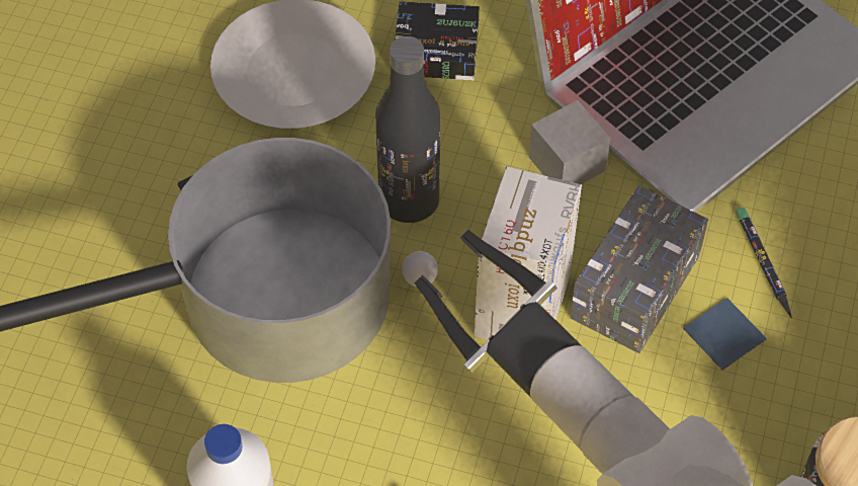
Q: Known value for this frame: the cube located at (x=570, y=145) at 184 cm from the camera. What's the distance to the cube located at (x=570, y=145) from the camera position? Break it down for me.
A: Distance ≈ 184.0 cm, as given
There's nothing to calculate: the depth is 184.0 cm.
